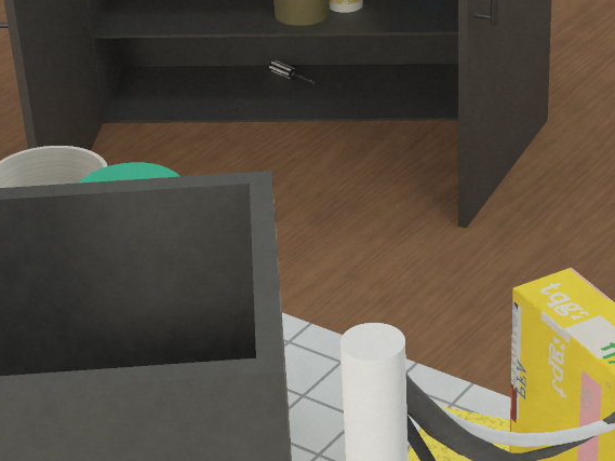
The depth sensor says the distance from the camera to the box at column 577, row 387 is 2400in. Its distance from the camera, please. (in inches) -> 2400in can't be right. It looks like about 33in.
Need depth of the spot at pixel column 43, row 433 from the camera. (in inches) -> 34in.
